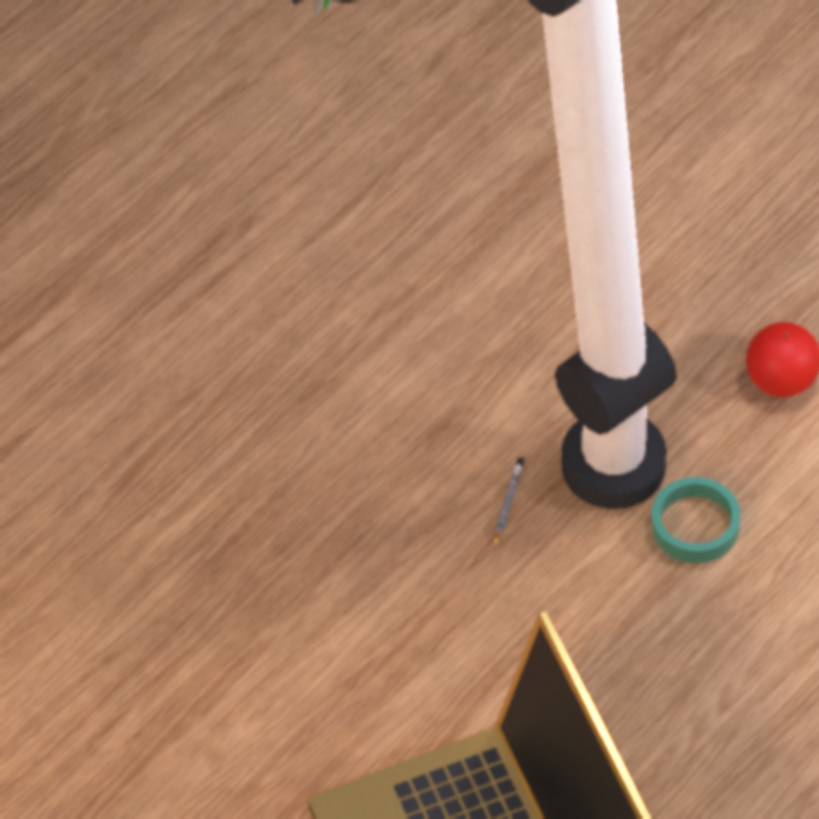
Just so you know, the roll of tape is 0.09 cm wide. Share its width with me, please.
I think there's been a mix-up: it looks like 0.09 meters, not 0.09 cm.
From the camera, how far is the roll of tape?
About 3.13 meters.
